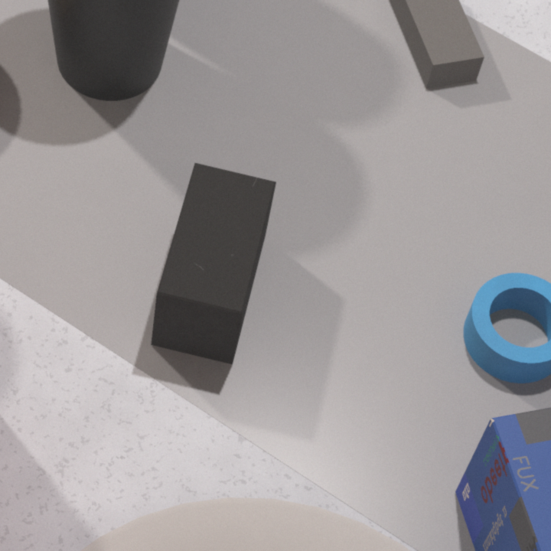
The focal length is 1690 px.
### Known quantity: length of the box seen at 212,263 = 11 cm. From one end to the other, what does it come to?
11 cm

